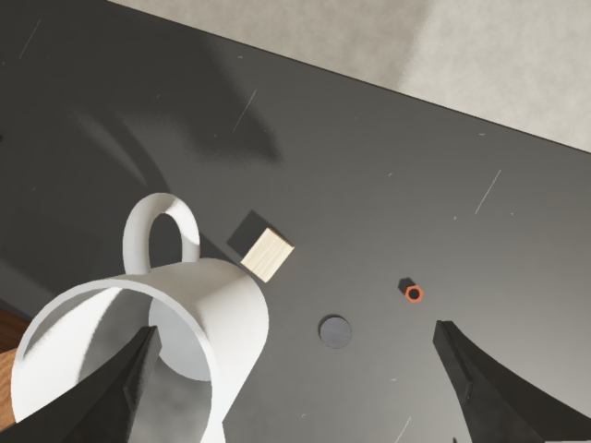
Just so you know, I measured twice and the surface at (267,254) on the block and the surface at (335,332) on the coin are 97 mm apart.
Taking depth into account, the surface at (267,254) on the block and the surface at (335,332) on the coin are 97 mm apart.
